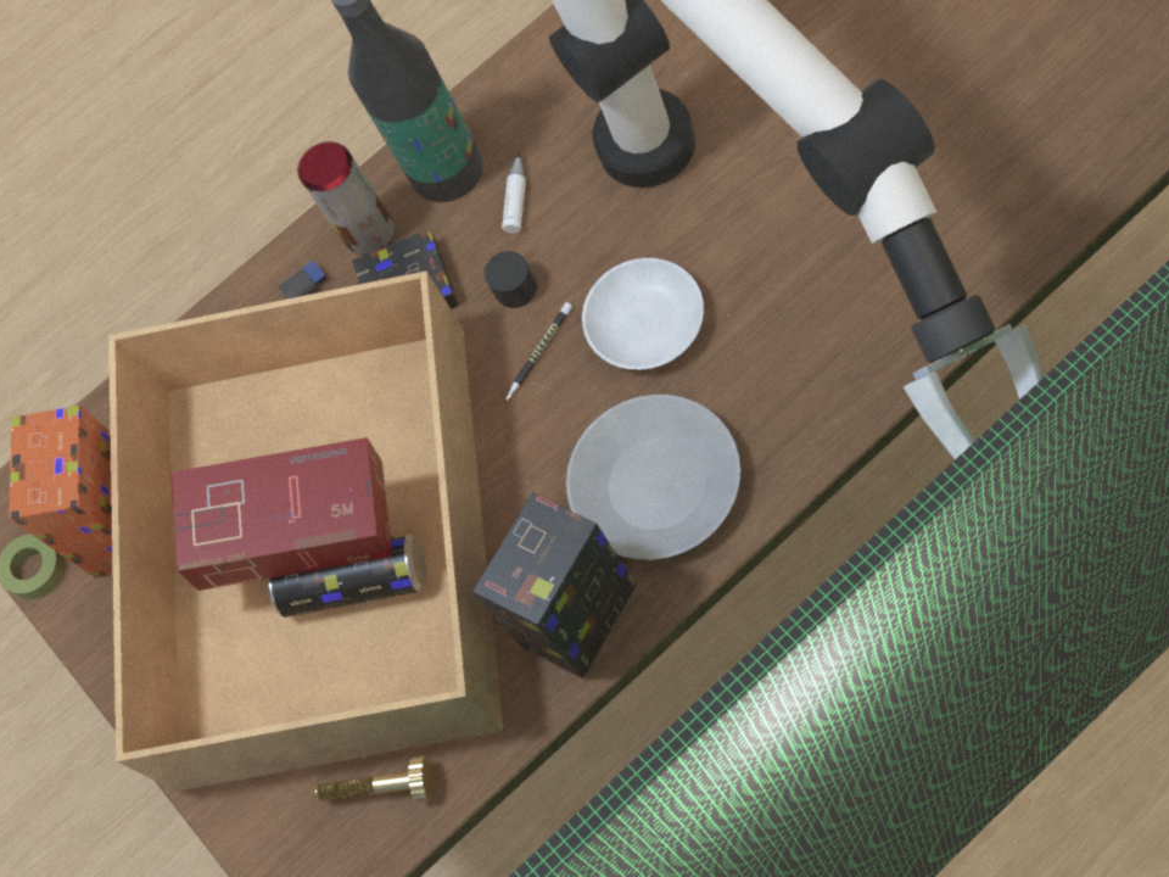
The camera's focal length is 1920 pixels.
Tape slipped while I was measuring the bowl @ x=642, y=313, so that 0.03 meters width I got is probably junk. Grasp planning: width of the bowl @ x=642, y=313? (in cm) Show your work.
Distance: about 180.8 cm
Edges: (600, 355), (685, 271)
Size in pixels = sqrt((685 - 600)^2 + (355 - 271)^2) = 120 px
Actual size = distance * size in pixels / focal length = 180.8 * 120 / 1920 = 11.3 cm
